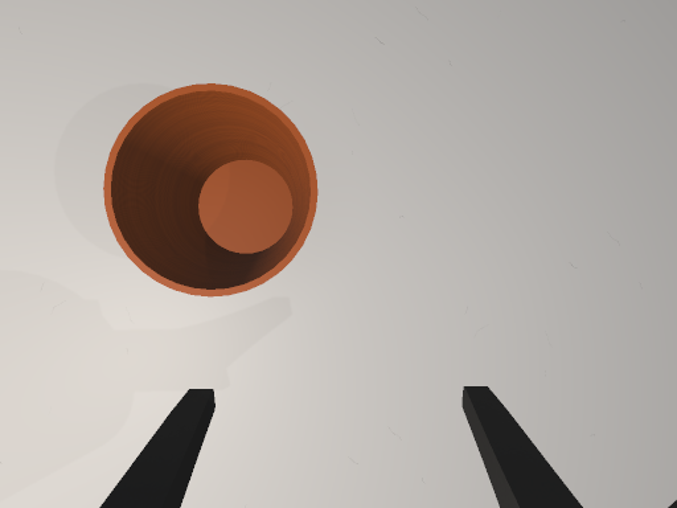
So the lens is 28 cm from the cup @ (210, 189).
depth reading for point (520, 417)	29 cm
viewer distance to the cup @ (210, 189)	28 cm
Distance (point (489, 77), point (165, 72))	20 cm
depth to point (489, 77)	29 cm
